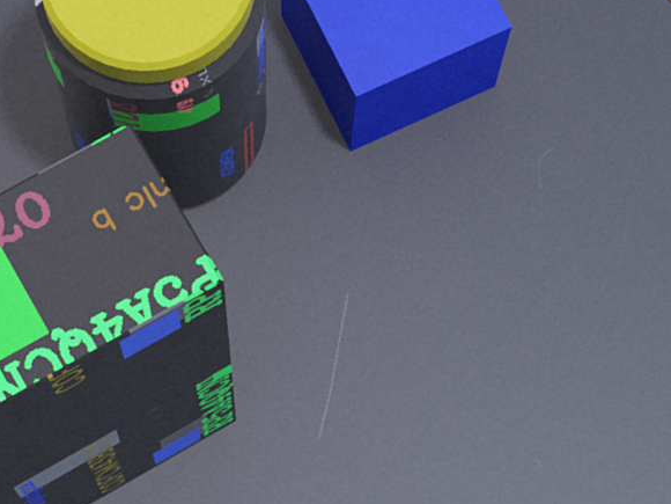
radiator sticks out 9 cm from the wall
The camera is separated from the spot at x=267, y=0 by 83 cm.
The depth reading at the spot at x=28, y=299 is 59 cm.
